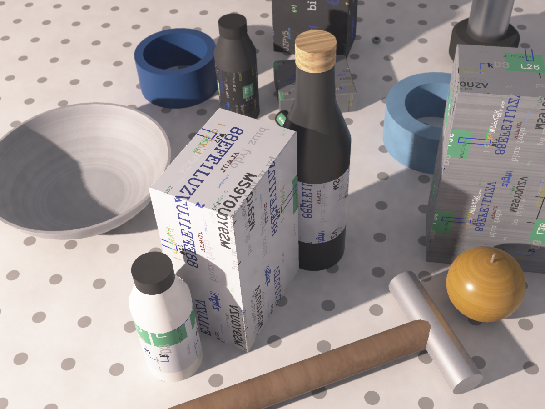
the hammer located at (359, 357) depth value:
56 centimeters
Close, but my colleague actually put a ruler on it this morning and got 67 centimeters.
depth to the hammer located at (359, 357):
67 centimeters
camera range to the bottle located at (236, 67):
89 centimeters
